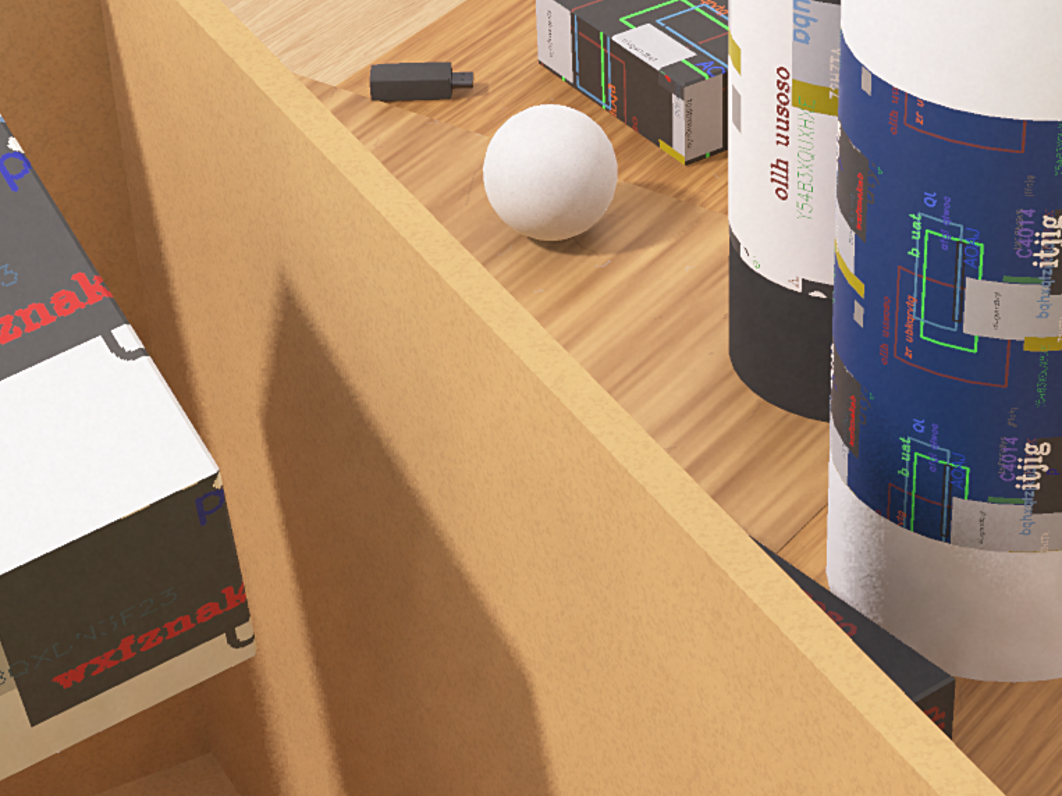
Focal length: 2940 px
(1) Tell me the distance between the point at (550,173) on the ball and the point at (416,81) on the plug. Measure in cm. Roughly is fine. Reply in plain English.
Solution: Straight-line distance, the point at (550,173) on the ball to the point at (416,81) on the plug: 11 cm.
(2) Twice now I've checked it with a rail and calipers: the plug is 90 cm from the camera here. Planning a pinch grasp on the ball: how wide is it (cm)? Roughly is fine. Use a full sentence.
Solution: The ball measures 4 cm across.
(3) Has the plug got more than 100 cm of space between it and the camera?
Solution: no
